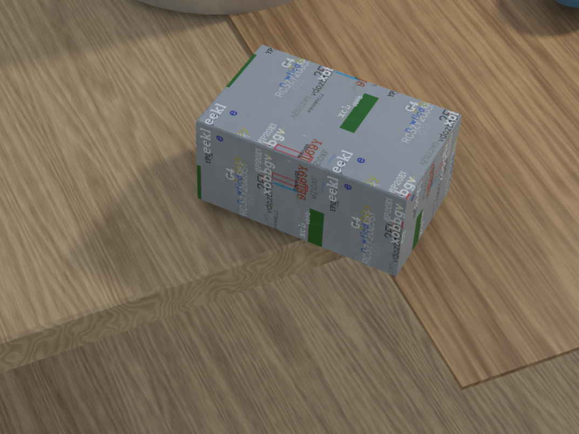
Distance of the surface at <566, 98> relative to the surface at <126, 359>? Approx. 104.2 cm.
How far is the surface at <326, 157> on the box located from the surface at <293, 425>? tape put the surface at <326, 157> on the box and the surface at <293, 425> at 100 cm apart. 100 cm.
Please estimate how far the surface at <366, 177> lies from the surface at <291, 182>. Approx. 4.3 cm.
